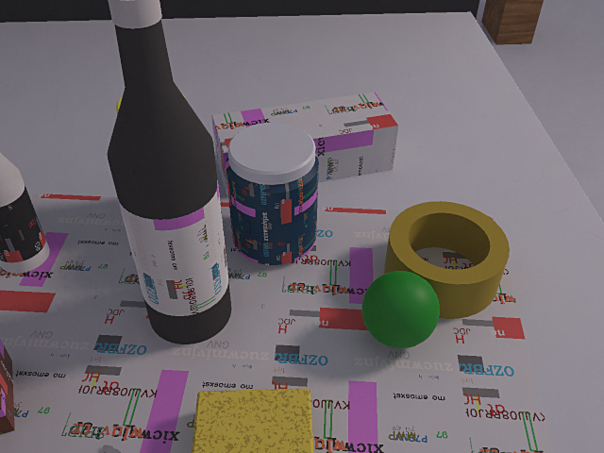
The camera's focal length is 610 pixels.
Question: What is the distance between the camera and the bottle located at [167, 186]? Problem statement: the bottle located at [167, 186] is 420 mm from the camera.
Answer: 420 mm

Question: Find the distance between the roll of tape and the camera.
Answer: 615 mm

